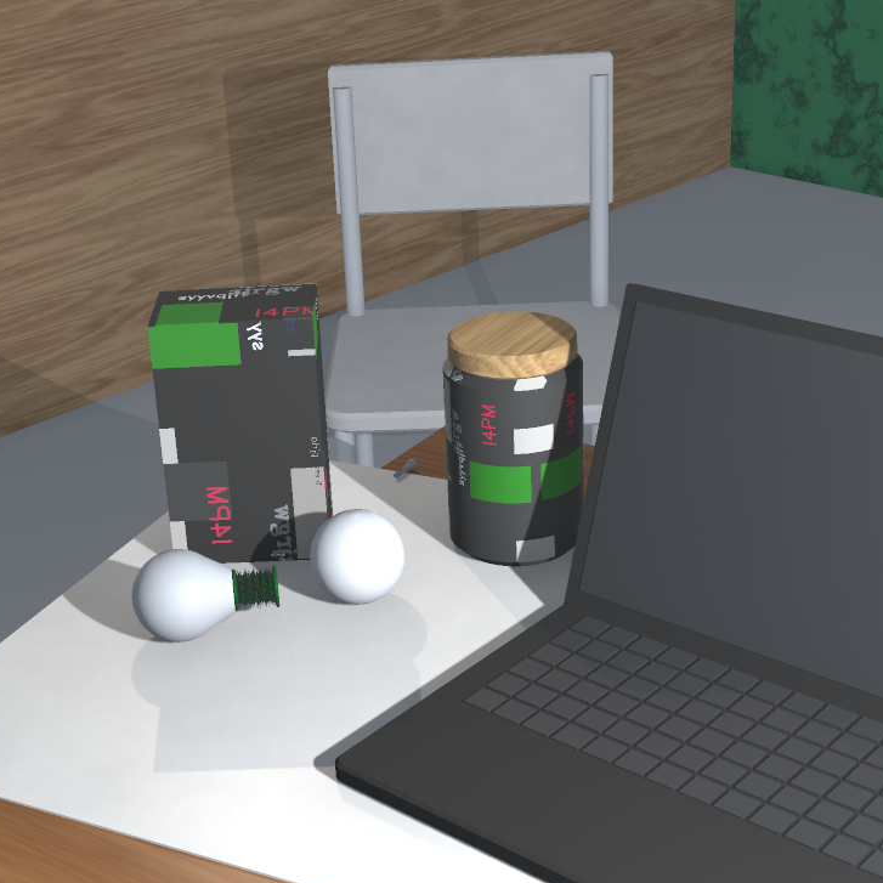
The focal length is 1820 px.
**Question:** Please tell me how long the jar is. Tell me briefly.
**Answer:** Maybe 15.5 cm.

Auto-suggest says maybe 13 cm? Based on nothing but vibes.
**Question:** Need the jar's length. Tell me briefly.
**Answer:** Roughly 15.5 cm at its longest.

